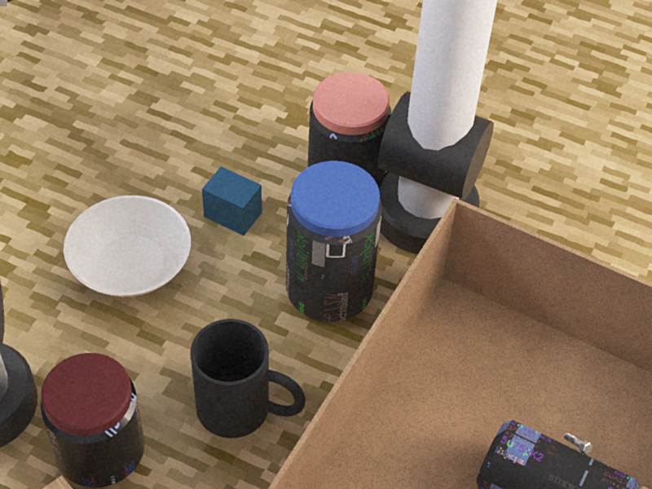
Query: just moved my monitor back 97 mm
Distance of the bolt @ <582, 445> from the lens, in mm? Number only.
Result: 1016
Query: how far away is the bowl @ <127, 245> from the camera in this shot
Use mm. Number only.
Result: 1197
